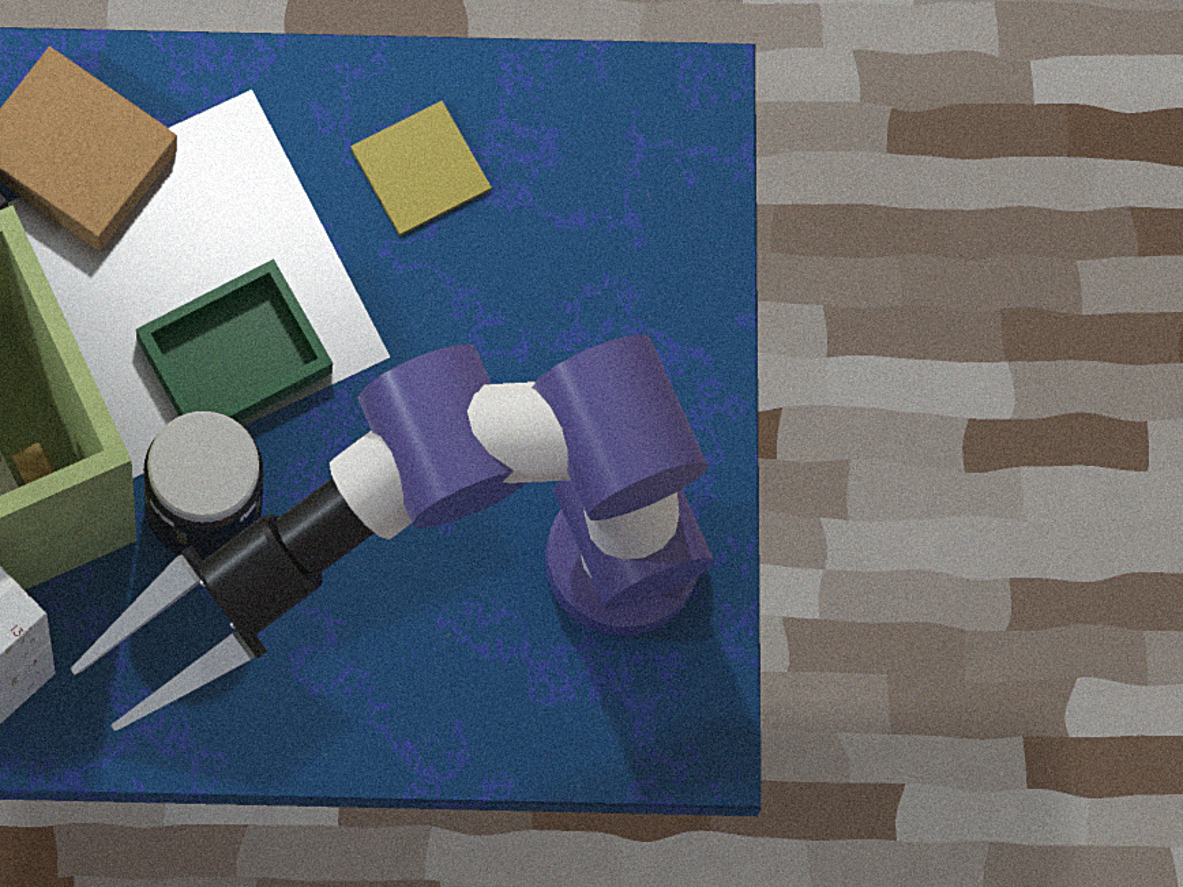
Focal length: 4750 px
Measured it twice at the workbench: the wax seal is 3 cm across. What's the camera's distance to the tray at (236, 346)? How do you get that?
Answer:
Physical size: about 11.7 cm
Endpoints: (164, 387), (304, 314)
Size in pixels = sqrt((304 - 164)^2 + (387 - 314)^2) = 158 px
Depth = focal length * physical size / size in pixels = 4750 * 11.7 / 158 = 351.7 cm
